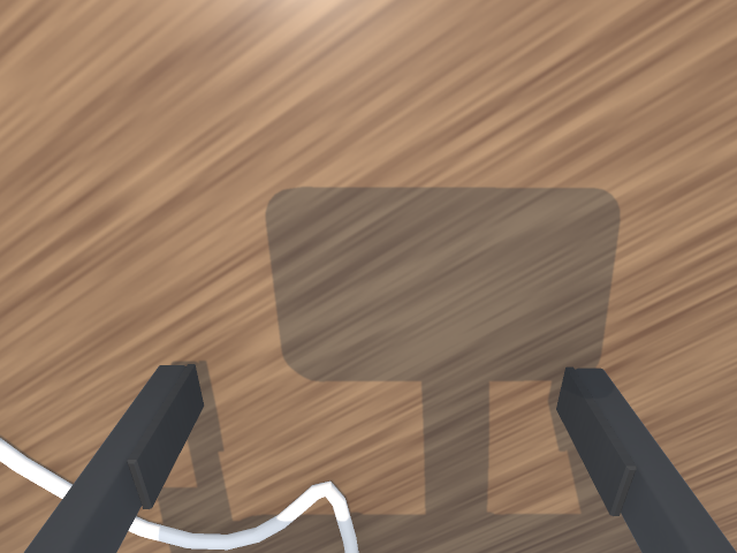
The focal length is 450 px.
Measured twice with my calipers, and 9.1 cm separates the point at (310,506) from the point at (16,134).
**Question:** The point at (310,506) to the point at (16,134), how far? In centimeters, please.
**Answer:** 9.1 cm

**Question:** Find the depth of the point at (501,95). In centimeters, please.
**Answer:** 7 cm

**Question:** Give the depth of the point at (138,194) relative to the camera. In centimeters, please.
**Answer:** 7.5 cm

